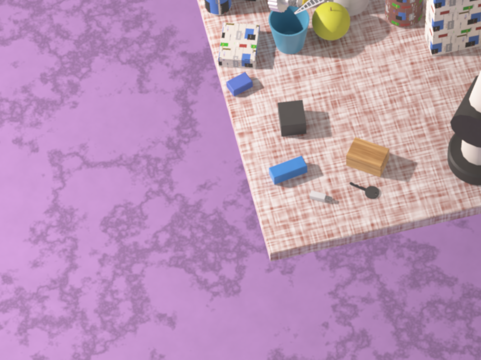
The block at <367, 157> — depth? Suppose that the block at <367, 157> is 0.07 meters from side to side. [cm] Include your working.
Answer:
Real size = 7.0 cm, as given
Endpoints: (348, 150), (386, 163)
Apparent size = √((386 - 348)² + (163 - 150)²) = 40 px
Focal length ≈ 1930 px
Distance from the camera = focal length × real size / apparent size = 1930 × 7.0 / 40 = 337.8 cm
